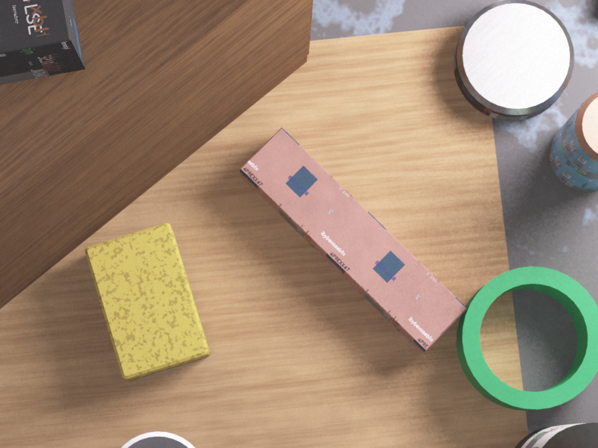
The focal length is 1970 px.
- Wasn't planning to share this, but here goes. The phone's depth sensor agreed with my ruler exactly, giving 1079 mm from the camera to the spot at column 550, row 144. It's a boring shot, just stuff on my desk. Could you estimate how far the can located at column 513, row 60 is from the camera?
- roughly 1057 mm
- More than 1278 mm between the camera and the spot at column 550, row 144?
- no
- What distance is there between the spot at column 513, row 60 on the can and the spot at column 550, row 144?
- roughly 54 mm
